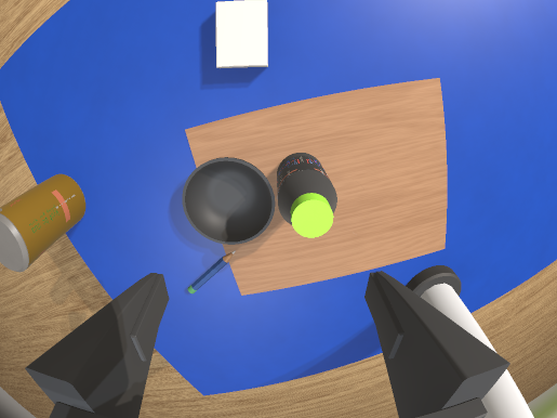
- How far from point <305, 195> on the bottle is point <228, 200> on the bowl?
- about 11.8 cm
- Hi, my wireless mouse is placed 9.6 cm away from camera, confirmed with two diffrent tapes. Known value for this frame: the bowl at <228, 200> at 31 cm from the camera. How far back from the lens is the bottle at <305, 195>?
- about 21.5 cm
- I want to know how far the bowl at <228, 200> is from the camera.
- 31 cm
